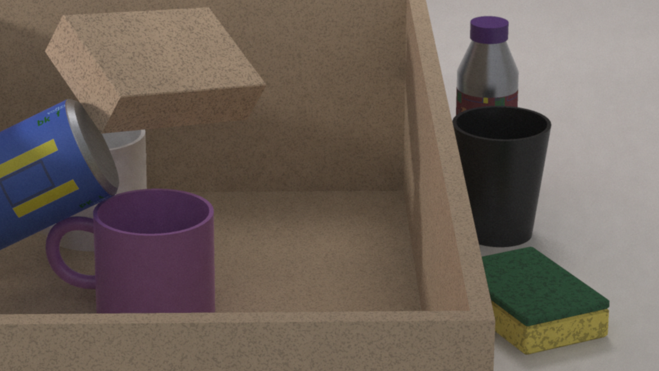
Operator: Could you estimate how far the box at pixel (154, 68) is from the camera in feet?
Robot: approximately 5.6 feet
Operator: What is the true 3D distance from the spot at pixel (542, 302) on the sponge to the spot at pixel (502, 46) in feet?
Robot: approximately 1 foot
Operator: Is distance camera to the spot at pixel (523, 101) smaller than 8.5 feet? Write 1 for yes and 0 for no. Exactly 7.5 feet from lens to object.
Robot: 1
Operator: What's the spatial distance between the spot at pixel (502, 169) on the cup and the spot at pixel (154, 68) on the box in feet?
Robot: approximately 1 foot
